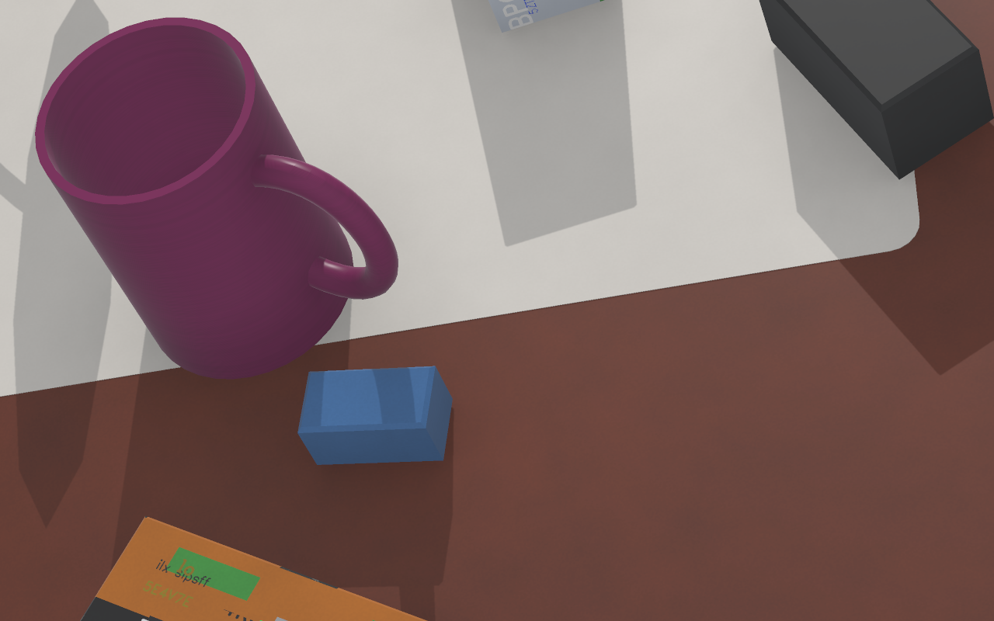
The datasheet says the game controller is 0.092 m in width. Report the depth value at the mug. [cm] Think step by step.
True span ~ 6.9 cm
Edge pixels: (108, 266), (288, 130)
Span in the image = sqrt((288 - 108)**2 + (266 - 130)**2) = 226 px
Focal length ~ 2970 px
Distance from the camera = focal length * true span / span in the image = 2970 * 6.9 / 226 = 90.7 cm
